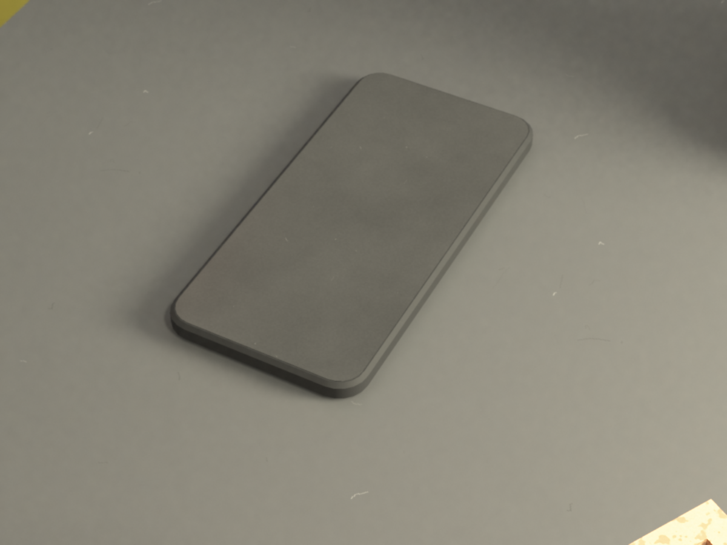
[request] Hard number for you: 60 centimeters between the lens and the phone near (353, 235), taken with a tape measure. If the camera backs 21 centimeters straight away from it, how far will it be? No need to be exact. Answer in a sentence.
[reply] It works out to 81 centimeters.
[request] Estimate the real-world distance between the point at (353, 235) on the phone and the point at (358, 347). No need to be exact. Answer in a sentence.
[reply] Taking depth into account, the point at (353, 235) on the phone and the point at (358, 347) are 6 centimeters apart.
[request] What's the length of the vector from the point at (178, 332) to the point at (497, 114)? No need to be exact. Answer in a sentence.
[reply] The Euclidean distance from the point at (178, 332) to the point at (497, 114) measures 16 centimeters.
